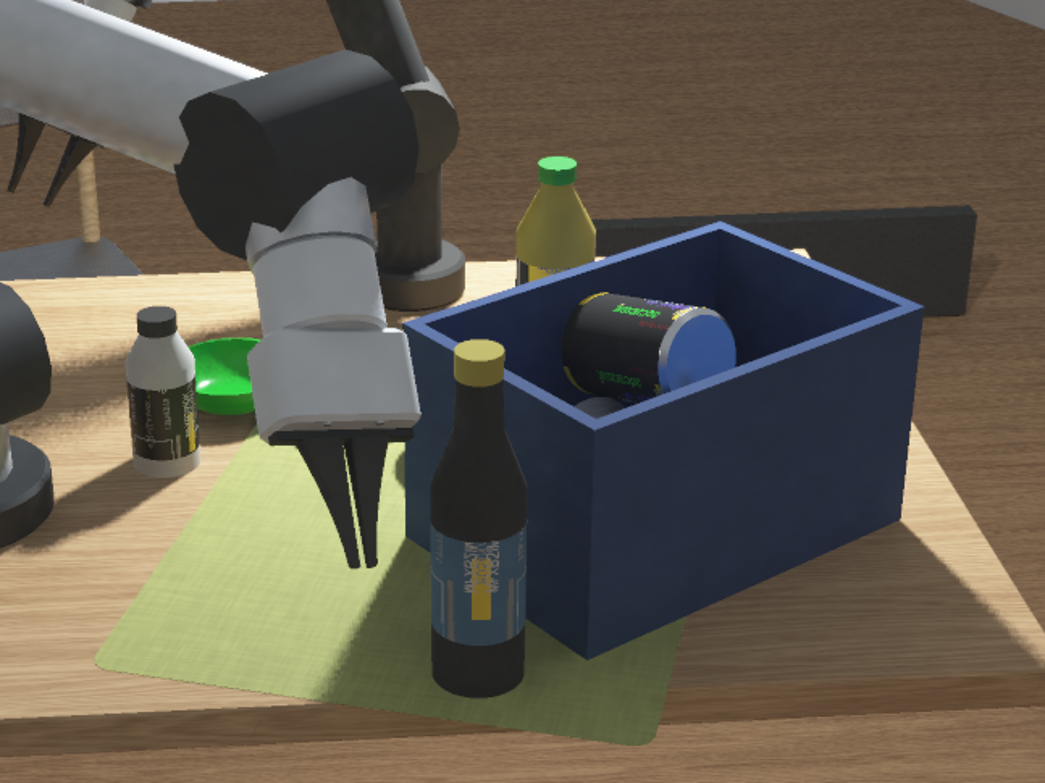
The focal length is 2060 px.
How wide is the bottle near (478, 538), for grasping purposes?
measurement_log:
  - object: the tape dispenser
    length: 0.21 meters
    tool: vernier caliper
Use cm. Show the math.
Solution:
Depth ≈ 126.5 cm
Edge pixels: (430, 519), (525, 519)
Apparent size = 525 − 430 = 95 px
Actual size = depth × apparent size ÷ focal length = 126.5 × 95 ÷ 2060 = 5.8 cm
